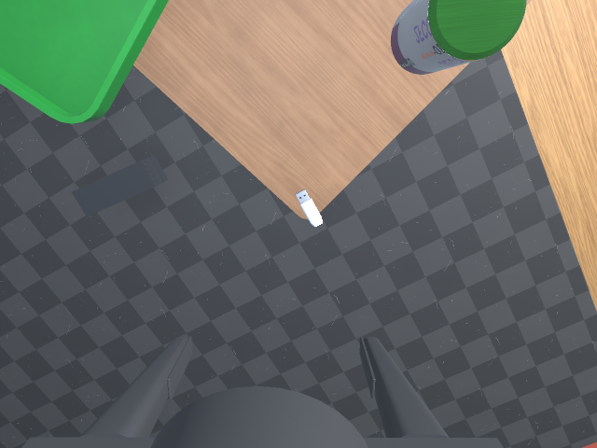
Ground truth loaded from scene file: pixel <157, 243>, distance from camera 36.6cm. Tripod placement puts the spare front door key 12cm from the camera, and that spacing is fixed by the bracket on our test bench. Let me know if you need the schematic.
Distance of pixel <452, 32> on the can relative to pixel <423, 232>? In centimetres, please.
19.1cm
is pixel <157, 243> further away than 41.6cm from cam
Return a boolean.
false
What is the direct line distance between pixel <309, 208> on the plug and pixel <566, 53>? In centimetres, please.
99cm
